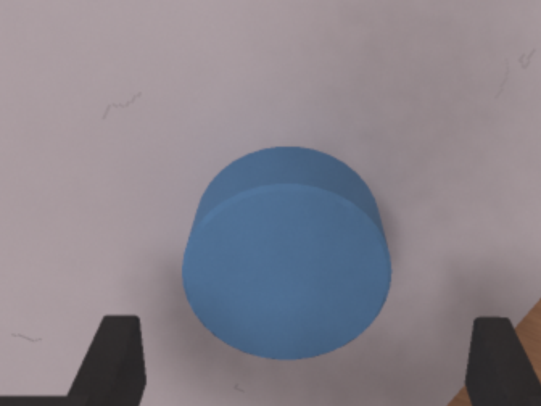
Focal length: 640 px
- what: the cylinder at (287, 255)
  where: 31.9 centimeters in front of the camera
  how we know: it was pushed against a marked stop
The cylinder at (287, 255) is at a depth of 31.9 centimeters.
